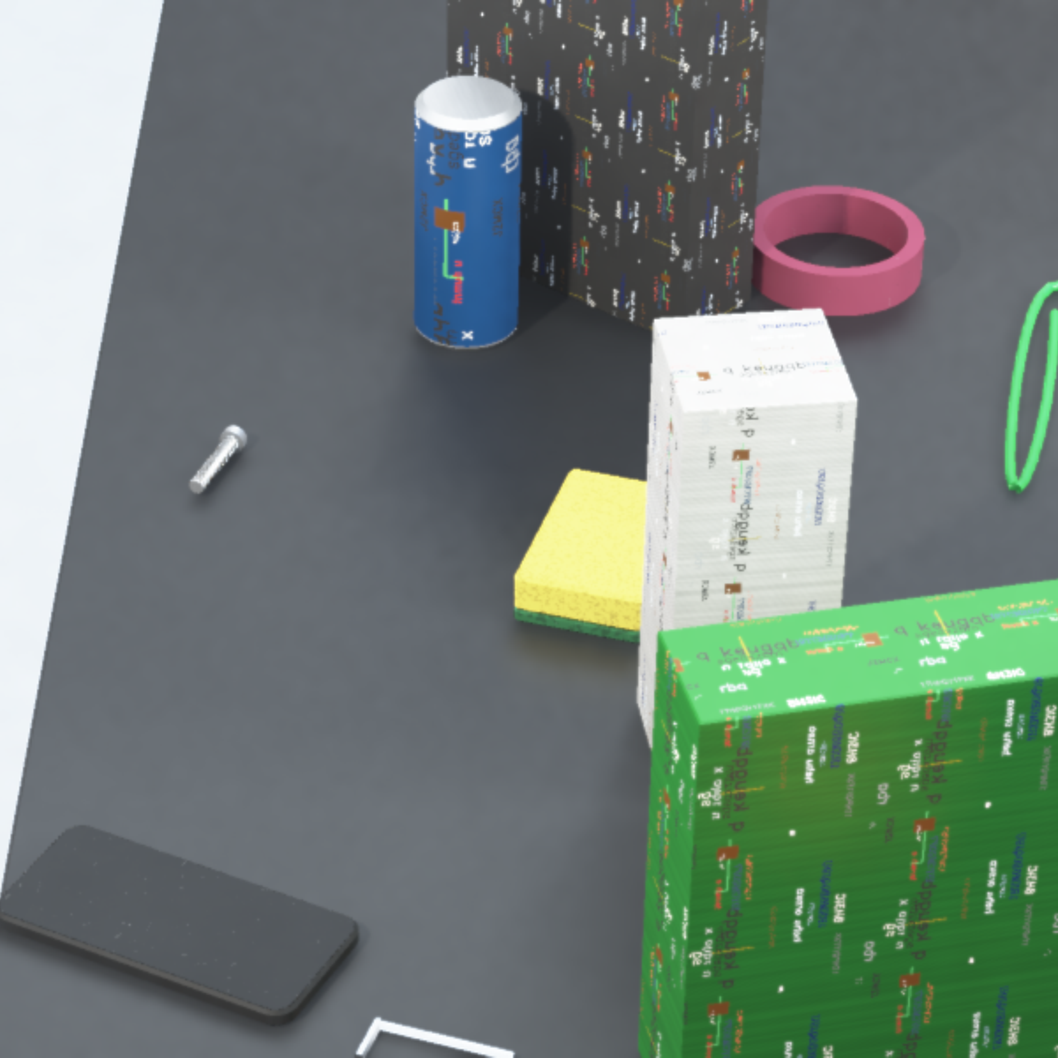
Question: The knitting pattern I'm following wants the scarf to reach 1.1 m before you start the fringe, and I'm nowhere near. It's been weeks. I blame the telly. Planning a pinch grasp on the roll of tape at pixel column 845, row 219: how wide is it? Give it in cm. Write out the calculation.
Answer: Depth ~ 213.7 cm
Edge pixels: (753, 245), (920, 255)
Size in pixels = sqrt((920 - 753)**2 + (255 - 245)**2) = 167 px
Focal length ~ 4110 px
Real size = depth * size in pixels / focal length = 213.7 * 167 / 4110 = 8.7 cm
